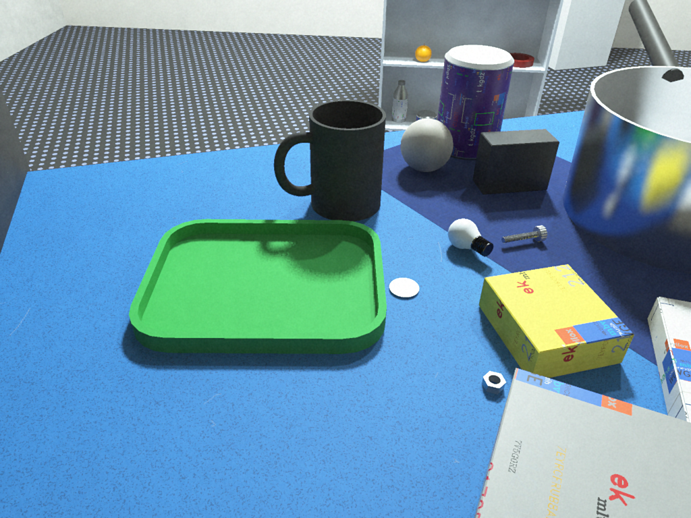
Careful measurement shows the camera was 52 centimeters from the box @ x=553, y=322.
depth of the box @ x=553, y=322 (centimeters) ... 52
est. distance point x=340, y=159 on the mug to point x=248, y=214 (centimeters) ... 14.8
